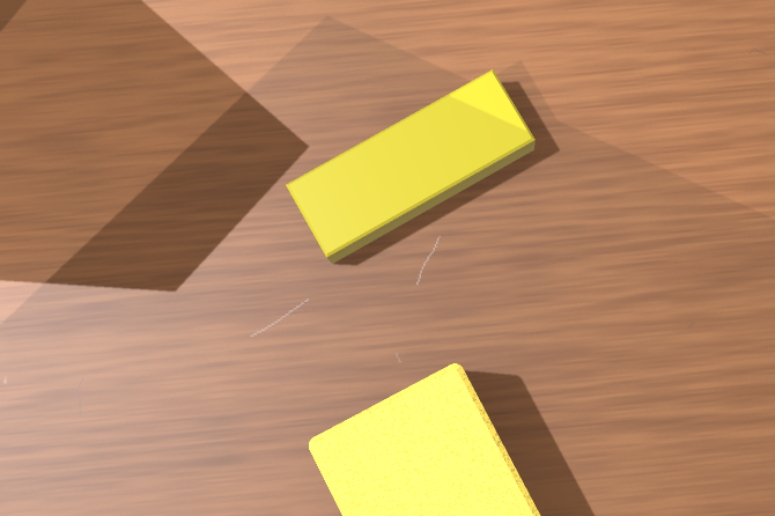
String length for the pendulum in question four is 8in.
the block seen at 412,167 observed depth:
15.6in.
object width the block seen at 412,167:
1.3in.
